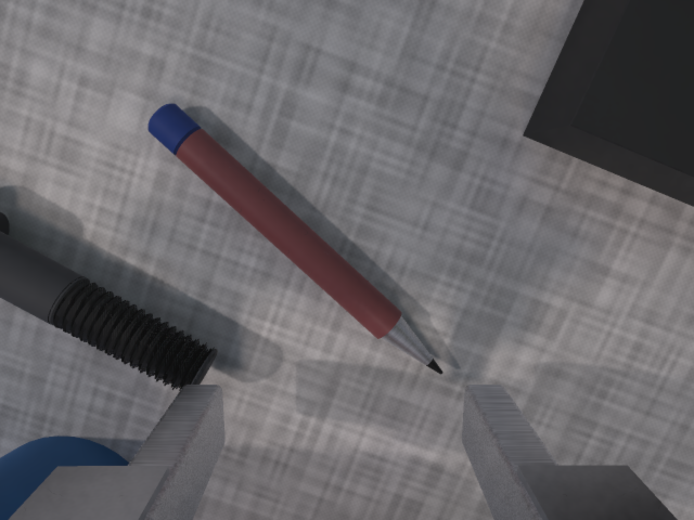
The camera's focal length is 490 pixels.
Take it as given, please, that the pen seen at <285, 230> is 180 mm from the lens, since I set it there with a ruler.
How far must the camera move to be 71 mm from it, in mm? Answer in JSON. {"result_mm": 109}
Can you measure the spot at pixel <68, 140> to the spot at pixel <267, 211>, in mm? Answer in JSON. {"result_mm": 85}
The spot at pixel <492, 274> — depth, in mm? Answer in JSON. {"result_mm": 195}
